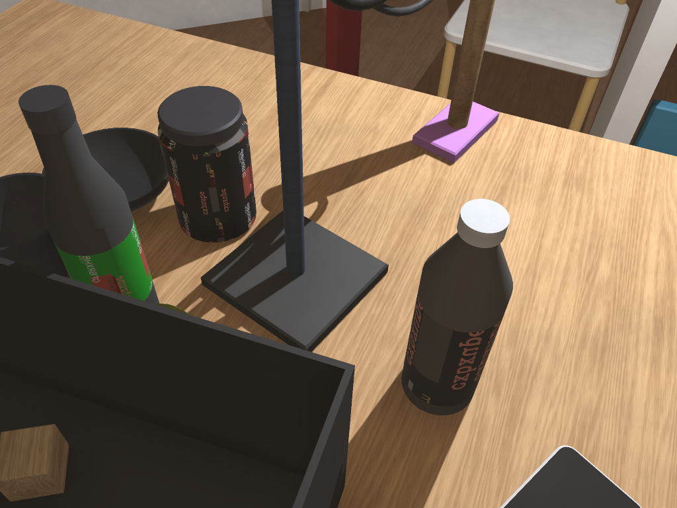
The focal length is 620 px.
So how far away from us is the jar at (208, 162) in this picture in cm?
about 54.1cm
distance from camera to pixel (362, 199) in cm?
about 67.2cm
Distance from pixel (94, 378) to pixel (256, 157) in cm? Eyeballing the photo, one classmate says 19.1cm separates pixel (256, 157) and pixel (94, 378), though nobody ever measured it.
about 33.9cm
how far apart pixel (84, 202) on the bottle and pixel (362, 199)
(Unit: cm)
about 31.8cm
